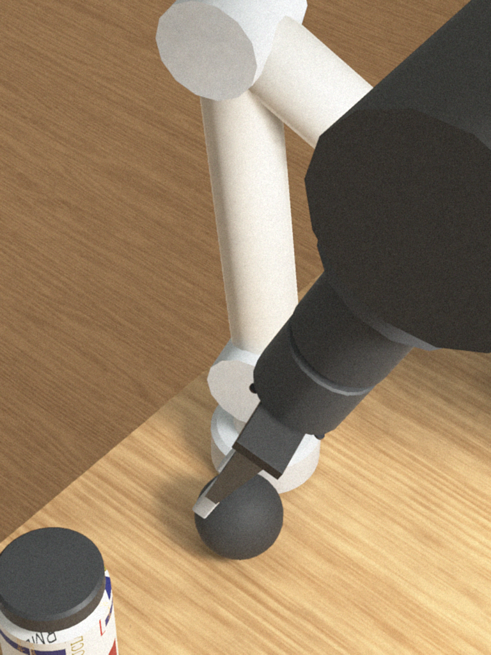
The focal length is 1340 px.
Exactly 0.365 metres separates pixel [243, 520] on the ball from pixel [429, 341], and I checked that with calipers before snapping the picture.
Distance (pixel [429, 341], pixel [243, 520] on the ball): 0.365 metres
